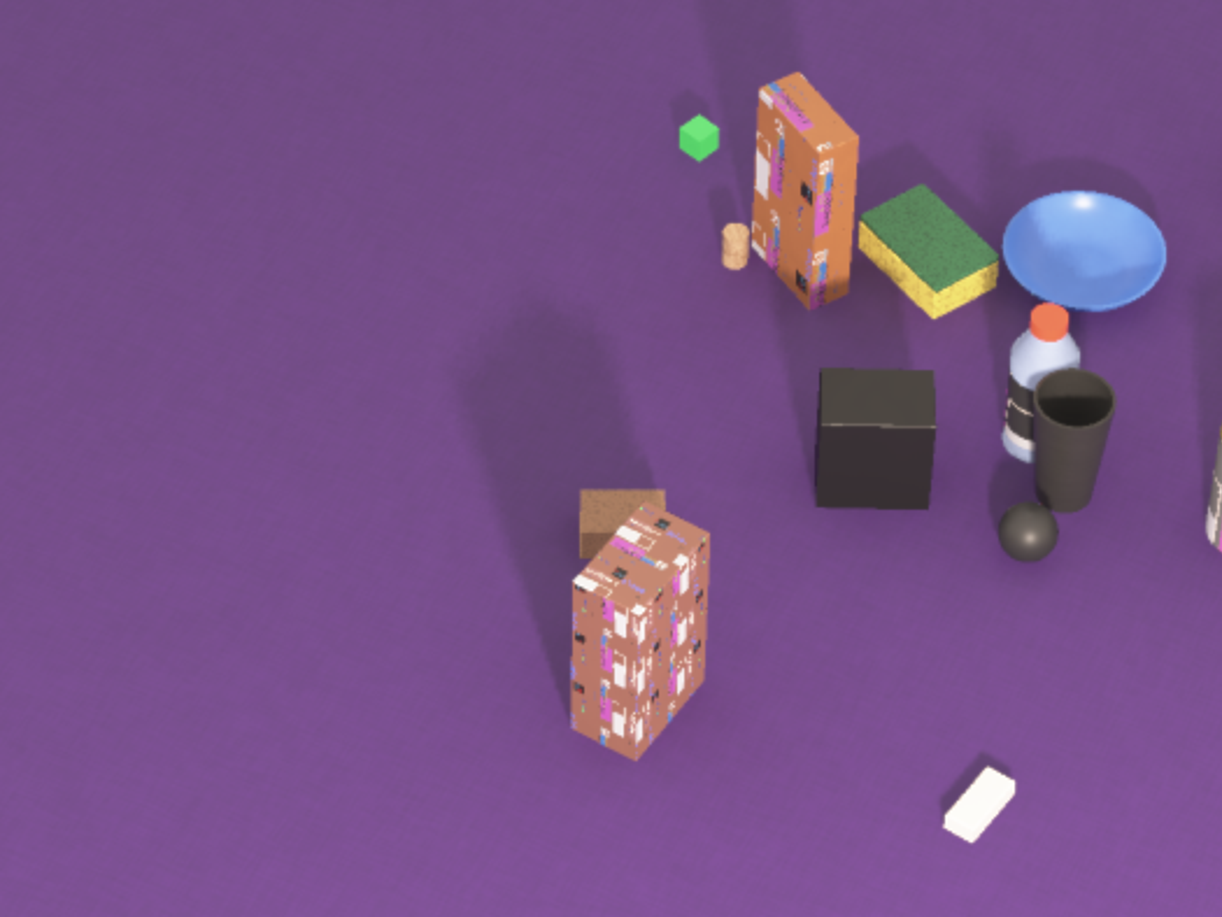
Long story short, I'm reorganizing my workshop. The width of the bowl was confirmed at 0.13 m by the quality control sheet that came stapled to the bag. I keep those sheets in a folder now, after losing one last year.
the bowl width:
0.13 m
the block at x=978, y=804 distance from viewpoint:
3.8 m
